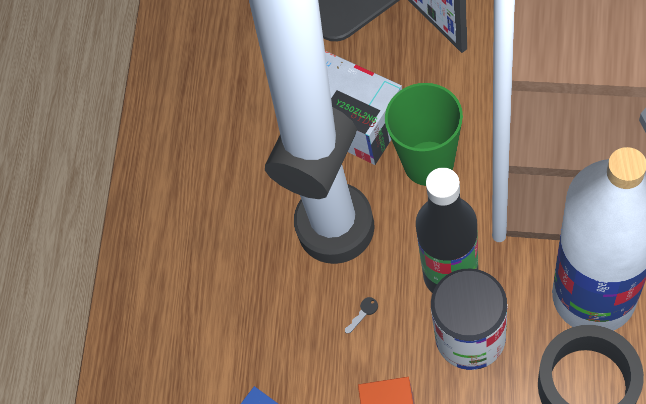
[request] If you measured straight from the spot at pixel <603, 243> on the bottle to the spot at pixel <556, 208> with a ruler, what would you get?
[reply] 10.1 inches.
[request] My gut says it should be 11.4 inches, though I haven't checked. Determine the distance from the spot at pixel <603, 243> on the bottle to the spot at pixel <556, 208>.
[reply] 10.1 inches.
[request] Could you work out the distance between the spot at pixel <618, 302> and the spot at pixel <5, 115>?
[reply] 64 inches.
